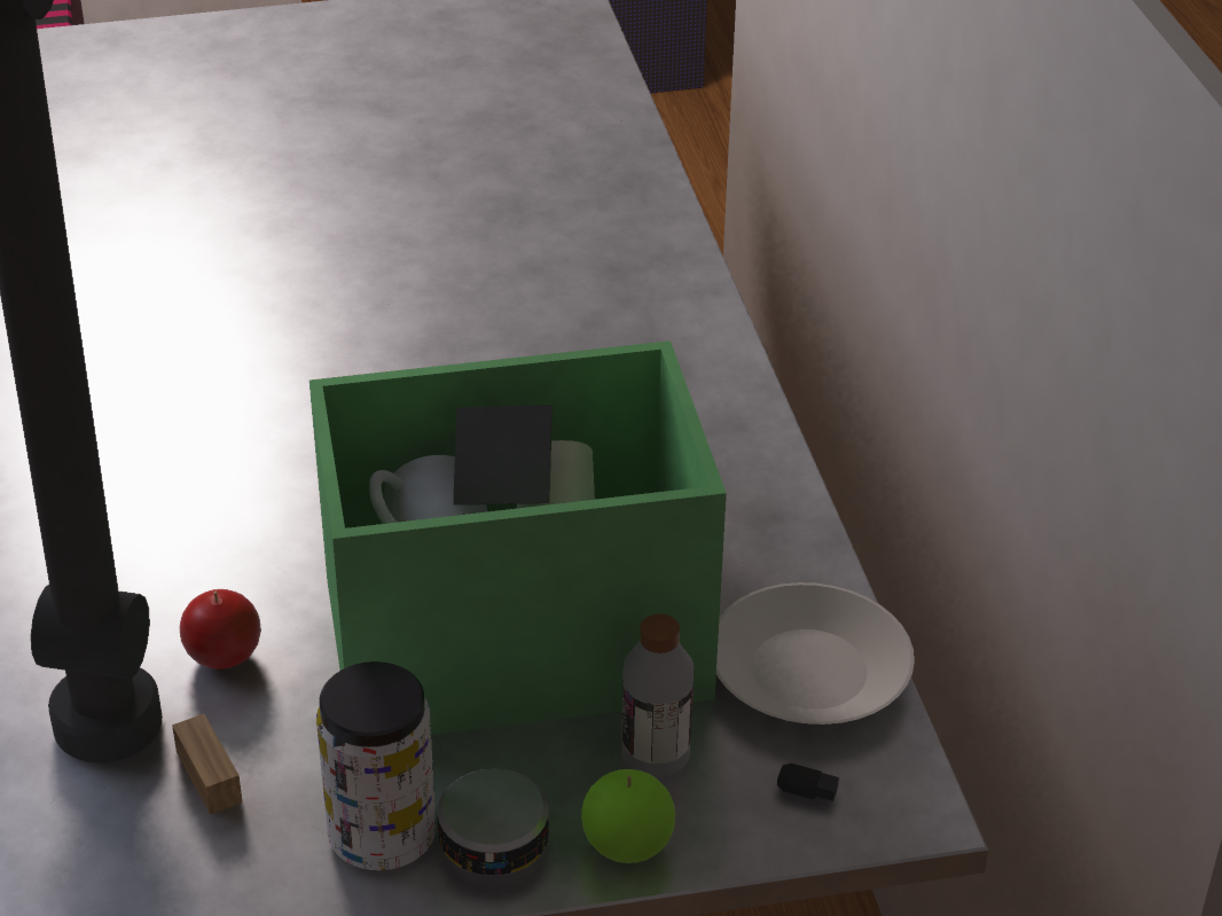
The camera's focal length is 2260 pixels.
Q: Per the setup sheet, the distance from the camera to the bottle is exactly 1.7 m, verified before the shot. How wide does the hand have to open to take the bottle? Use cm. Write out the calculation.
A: Distance ≈ 170.0 cm, as given
Edges: (622, 694), (691, 696)
Size in pixels = √((691 − 622)² + (696 − 694)²) = 69 px
Real size = distance × size in pixels / focal length = 170.0 × 69 / 2260 = 5.2 cm
